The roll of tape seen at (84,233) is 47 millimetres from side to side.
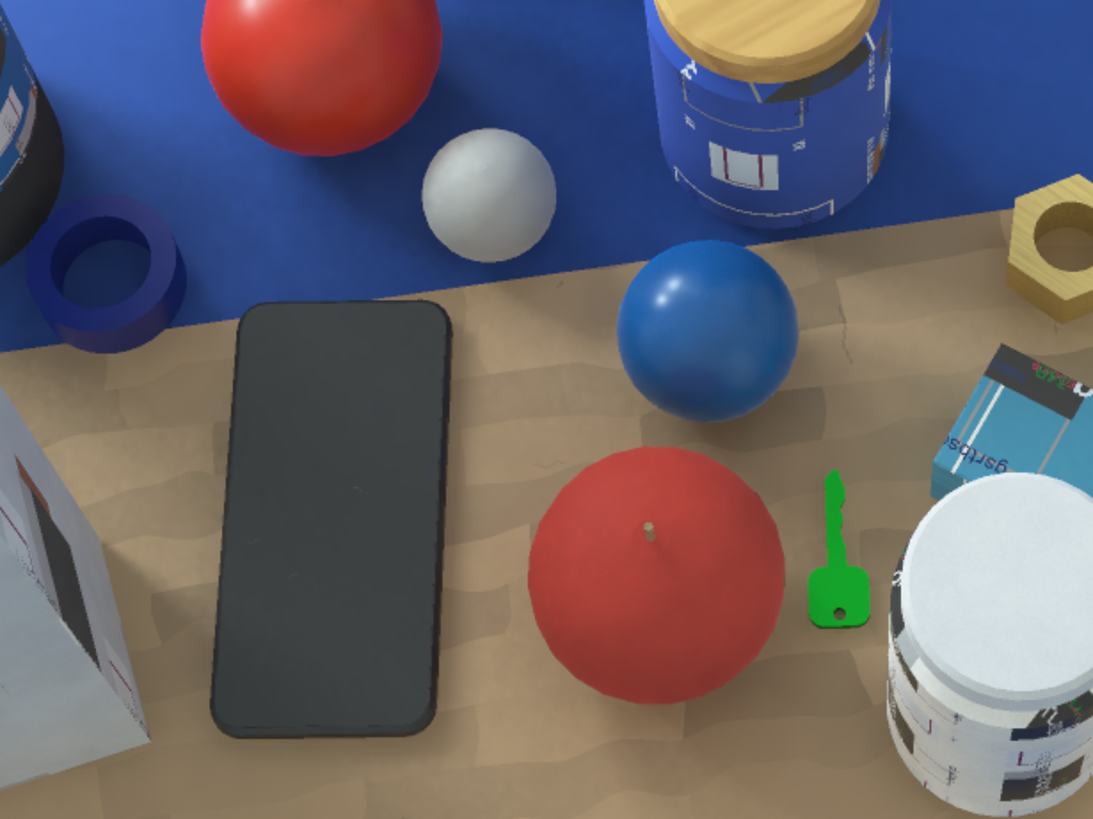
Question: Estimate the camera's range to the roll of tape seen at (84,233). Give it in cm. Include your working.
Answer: Real span ≈ 4.7 cm (your figure)
Edge pixels: (39, 307), (174, 239)
Span in pixels = √((174 − 39)² + (307 − 239)²) = 151 px
Focal length ≈ 3280 px
Depth = focal length × real span ÷ span in pixels = 3280 × 4.7 ÷ 151 = 102.1 cm
